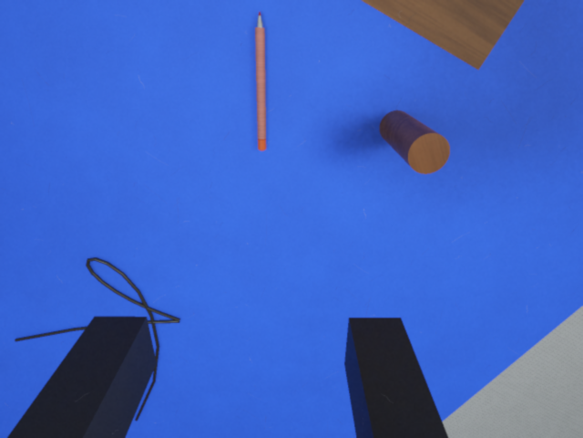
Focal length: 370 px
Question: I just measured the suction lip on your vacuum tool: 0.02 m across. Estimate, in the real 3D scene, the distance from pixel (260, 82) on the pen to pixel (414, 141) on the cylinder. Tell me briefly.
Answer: Looks like 0.124 m.

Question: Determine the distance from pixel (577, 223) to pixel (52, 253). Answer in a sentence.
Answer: It comes to 0.495 m.

